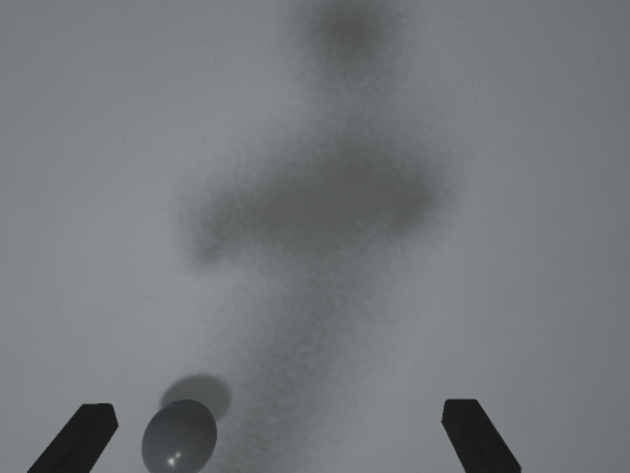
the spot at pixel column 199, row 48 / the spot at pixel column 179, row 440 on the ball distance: 211 millimetres
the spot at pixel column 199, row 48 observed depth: 166 millimetres
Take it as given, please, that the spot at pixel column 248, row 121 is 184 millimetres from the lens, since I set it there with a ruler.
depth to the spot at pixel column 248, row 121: 184 millimetres
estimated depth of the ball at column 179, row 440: 171 millimetres
